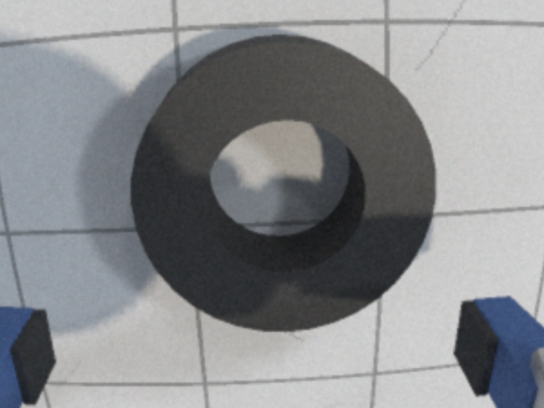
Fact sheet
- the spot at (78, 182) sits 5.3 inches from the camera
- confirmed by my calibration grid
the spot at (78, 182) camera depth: 5.3 inches
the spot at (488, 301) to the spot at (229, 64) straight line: 2.6 inches
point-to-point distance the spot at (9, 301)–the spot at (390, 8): 4.7 inches
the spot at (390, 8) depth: 4.9 inches
